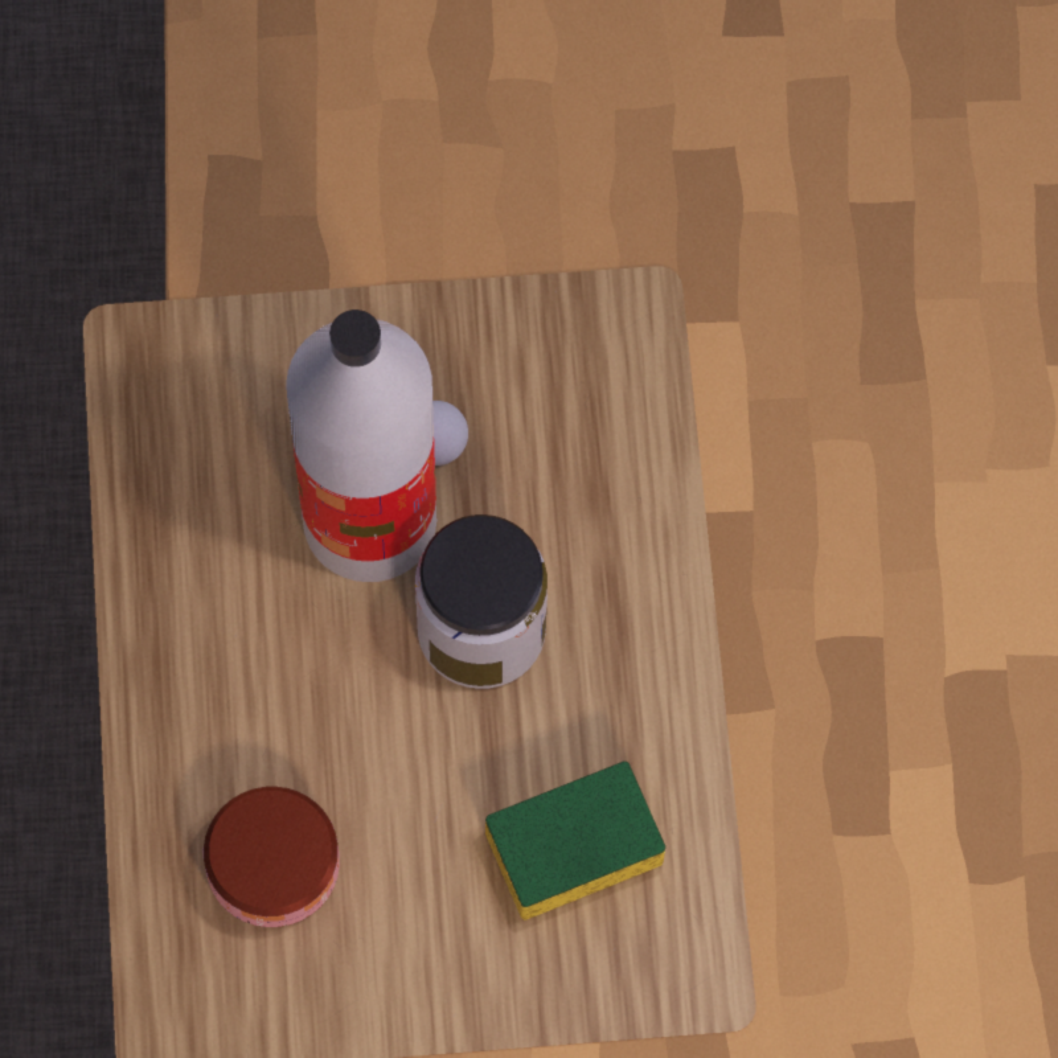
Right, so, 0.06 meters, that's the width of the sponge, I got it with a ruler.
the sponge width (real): 0.06 meters
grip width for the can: 0.07 meters
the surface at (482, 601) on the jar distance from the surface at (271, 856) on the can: 0.18 meters
